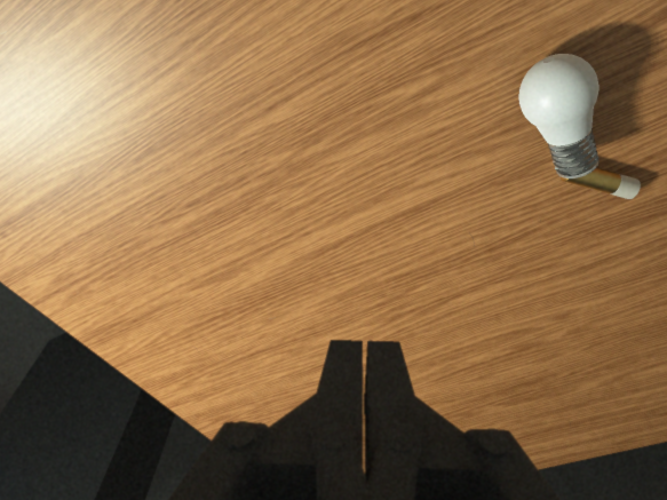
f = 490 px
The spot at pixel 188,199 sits 36.8 cm from the camera.
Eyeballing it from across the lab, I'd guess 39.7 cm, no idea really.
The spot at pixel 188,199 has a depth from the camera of 36.8 cm.
